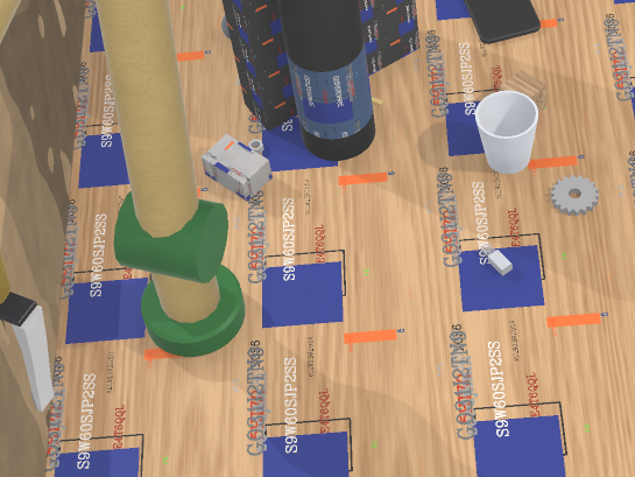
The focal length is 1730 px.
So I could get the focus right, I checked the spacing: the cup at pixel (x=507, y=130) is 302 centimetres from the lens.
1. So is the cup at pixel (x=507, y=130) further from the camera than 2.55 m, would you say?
yes
